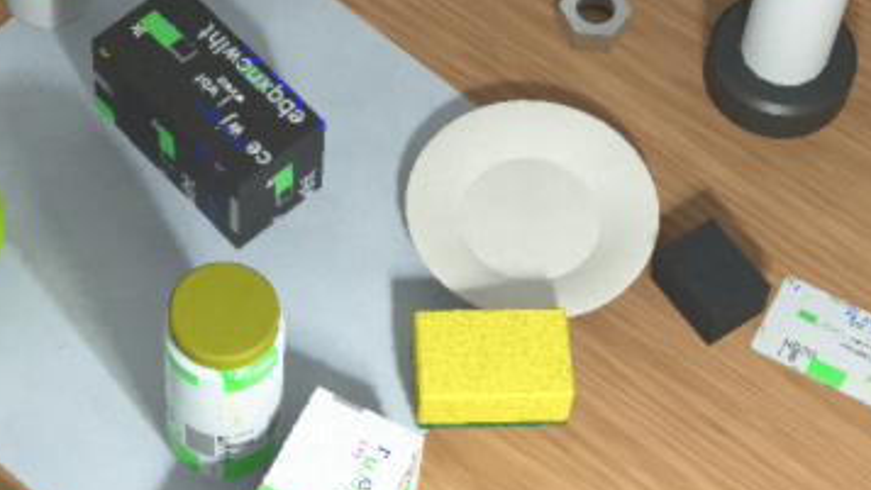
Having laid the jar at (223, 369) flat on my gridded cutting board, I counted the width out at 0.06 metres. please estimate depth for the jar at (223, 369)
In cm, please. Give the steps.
Physical size ≈ 6.0 cm (as stated)
Edges: (167, 370), (281, 370)
Size in pixels = 281 - 167 = 114 px
Focal length ≈ 2900 px
Depth = focal length * physical size / size in pixels = 2900 * 6.0 / 114 = 152.6 cm
